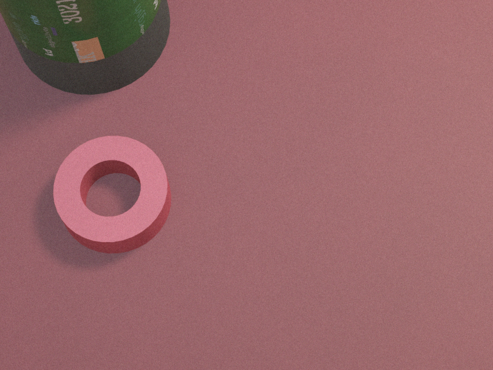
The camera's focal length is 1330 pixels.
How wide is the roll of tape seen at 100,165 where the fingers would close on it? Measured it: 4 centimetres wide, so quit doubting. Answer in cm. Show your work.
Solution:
True size = 4.0 cm, as given
There's nothing to calculate: the width is 4.0 cm.
